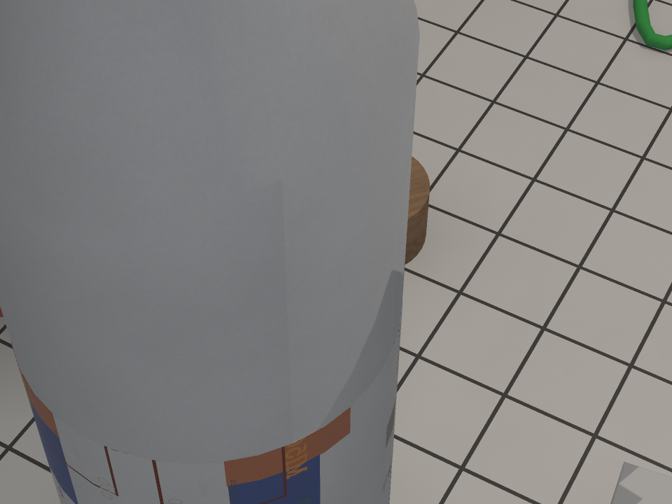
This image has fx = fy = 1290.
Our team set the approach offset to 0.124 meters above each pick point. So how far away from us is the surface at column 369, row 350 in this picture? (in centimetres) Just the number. 26.6
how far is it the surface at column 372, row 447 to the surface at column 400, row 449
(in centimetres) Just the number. 15.2
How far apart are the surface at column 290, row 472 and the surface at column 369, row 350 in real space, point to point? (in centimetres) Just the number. 3.2
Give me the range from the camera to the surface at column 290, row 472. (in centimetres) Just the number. 27.4
